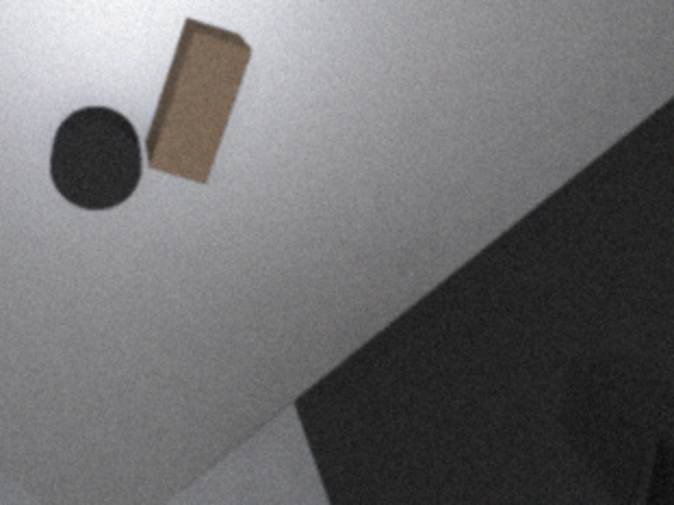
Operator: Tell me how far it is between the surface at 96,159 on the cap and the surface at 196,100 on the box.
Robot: 5.2 centimeters.
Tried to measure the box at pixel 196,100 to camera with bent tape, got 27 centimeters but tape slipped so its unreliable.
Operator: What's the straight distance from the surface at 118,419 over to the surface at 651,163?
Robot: 78.3 centimeters.
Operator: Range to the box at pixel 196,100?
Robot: 40.4 centimeters.
